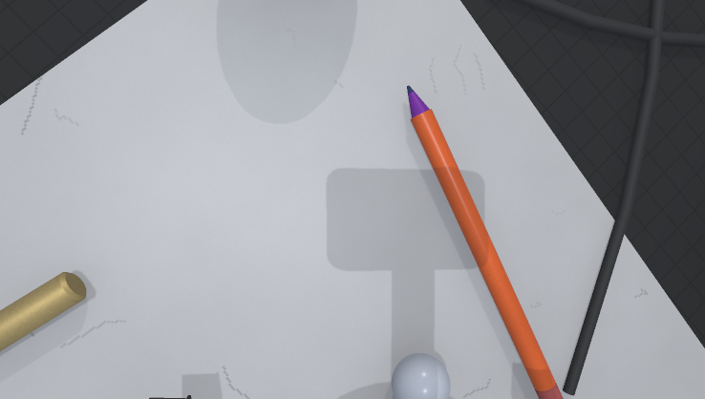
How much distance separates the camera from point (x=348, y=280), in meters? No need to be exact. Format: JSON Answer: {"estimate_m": 0.15}
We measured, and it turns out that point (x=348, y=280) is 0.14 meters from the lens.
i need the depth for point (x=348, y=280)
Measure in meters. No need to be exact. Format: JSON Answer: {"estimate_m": 0.14}
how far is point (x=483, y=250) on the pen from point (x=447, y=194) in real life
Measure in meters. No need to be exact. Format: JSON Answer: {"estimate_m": 0.02}
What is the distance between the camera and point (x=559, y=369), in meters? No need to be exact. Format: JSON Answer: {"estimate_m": 0.15}
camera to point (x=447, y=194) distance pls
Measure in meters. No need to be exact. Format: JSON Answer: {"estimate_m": 0.14}
